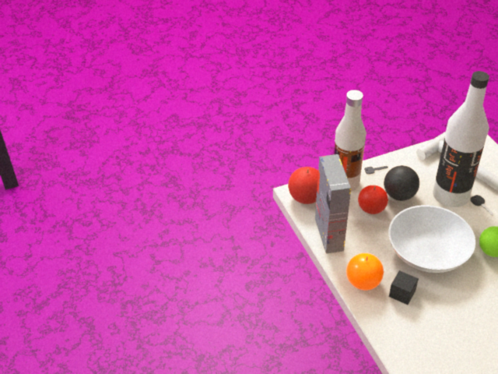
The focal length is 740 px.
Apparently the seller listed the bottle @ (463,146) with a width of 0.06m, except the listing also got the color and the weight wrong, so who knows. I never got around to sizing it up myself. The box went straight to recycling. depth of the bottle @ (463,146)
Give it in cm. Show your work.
Actual size ≈ 7.3 cm
Endpoints: (446, 134), (484, 143)
Size in pixels = √((484 - 446)² + (143 - 134)²) = 39 px
Distance = focal length × actual size / size in pixels = 740 × 7.3 / 39 = 138.5 cm
